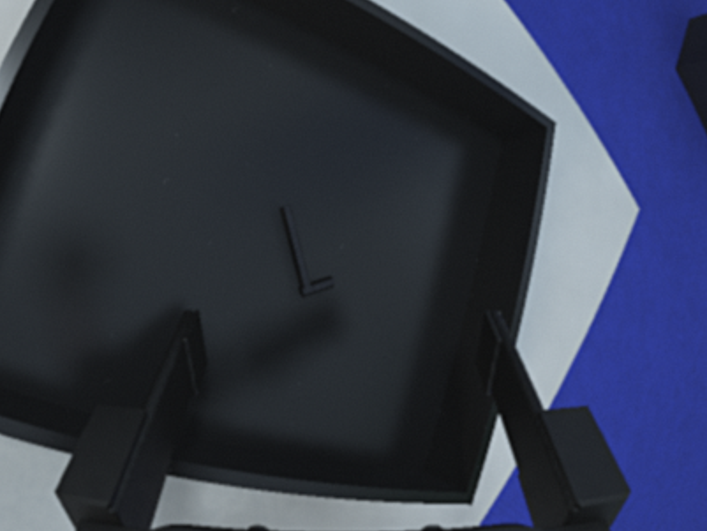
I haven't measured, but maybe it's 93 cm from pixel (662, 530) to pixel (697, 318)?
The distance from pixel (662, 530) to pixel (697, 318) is 86.4 cm.
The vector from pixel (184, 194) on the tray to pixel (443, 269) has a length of 12.4 cm.
